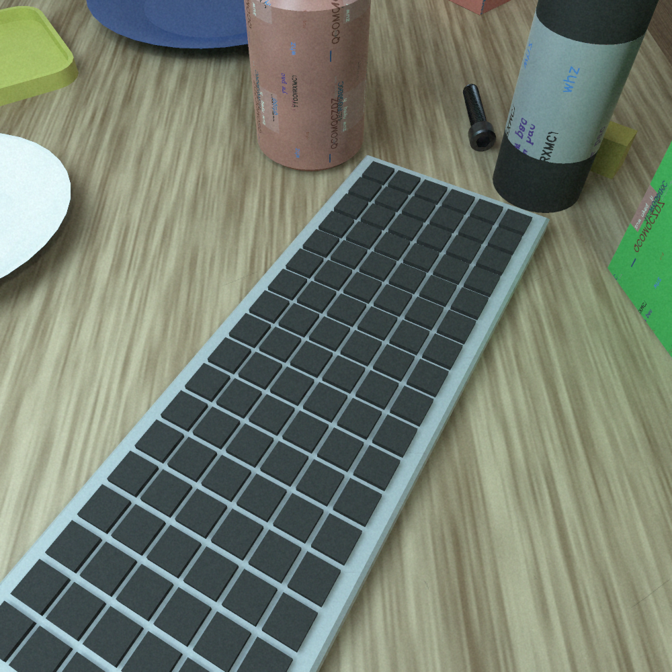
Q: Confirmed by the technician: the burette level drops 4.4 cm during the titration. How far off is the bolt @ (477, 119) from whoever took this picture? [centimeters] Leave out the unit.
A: 46.3
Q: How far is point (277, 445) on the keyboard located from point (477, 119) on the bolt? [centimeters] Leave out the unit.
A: 29.5
